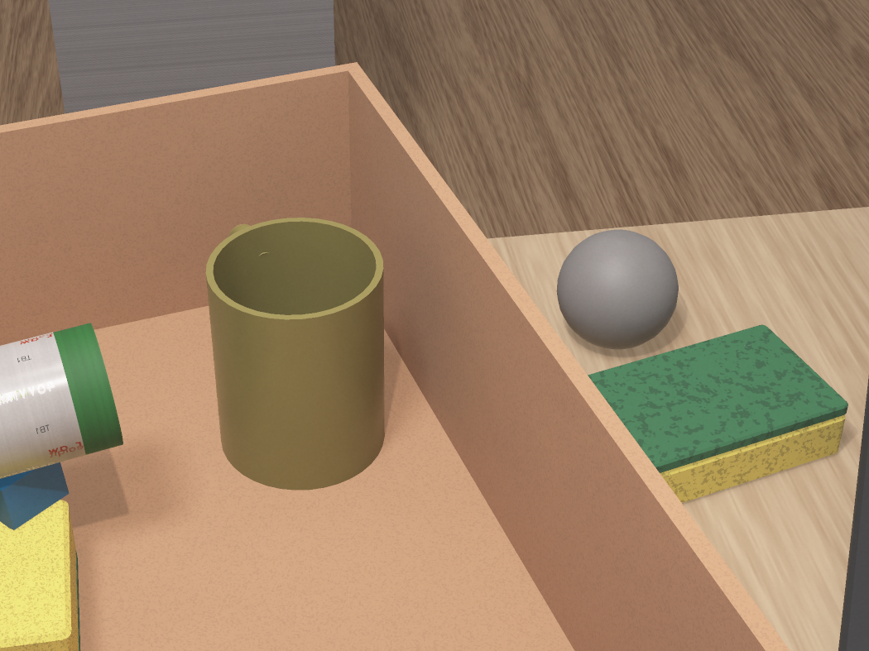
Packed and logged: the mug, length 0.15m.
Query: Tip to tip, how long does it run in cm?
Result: 15 centimetres.
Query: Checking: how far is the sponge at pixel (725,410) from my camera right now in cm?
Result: Depth: 85.8 centimetres.
